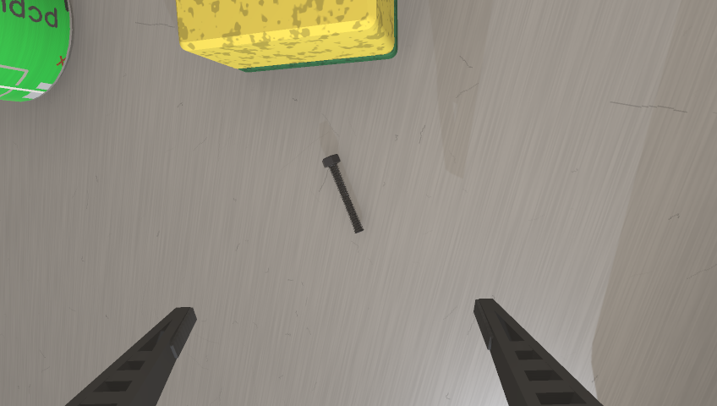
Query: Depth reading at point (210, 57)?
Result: 124 mm
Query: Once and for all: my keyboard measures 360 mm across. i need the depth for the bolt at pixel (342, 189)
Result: 140 mm
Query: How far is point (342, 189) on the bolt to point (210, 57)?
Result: 65 mm
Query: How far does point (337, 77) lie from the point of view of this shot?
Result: 139 mm
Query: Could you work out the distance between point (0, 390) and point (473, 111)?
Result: 313 mm
